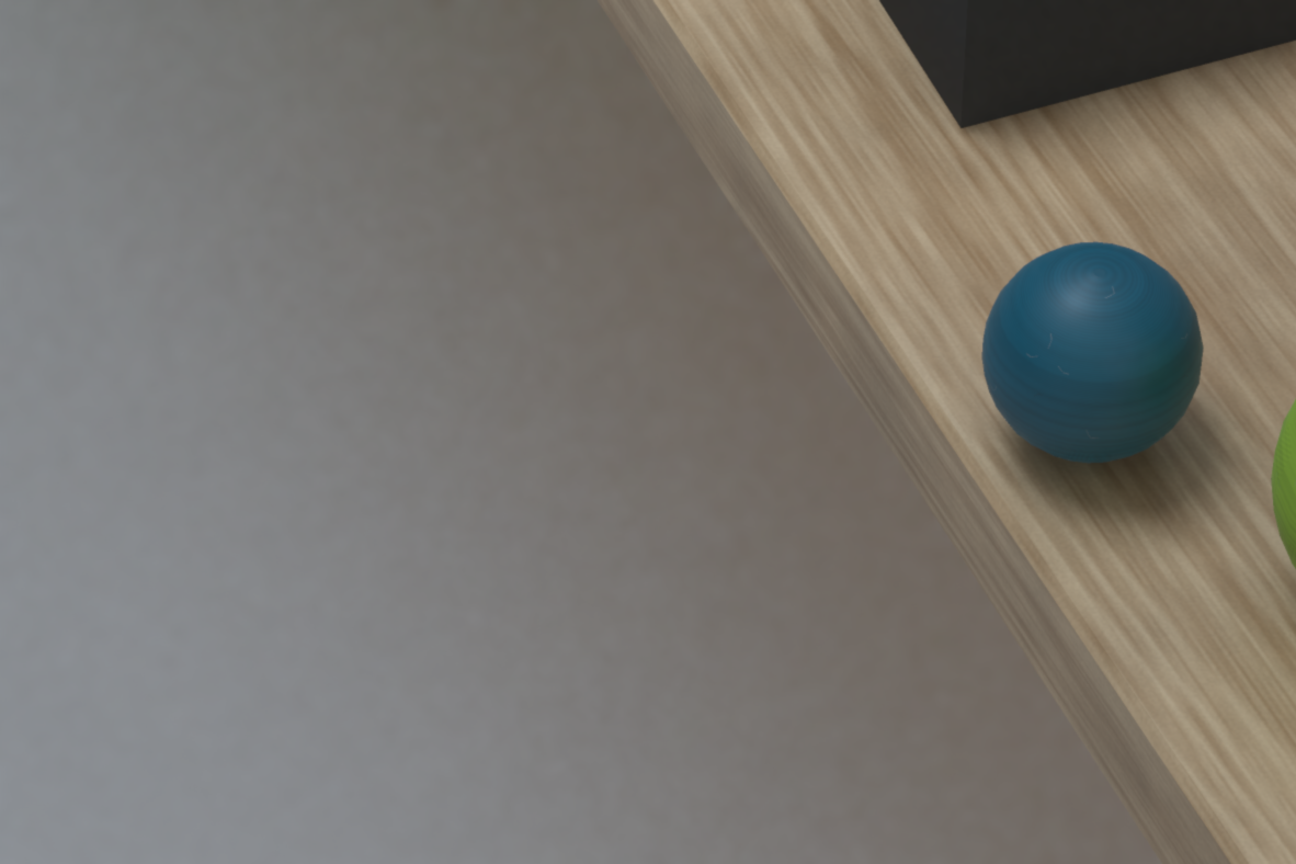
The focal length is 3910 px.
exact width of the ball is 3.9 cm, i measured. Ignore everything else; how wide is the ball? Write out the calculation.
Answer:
Physical size ≈ 3.9 cm (as stated)
Answer: 3.9 cm
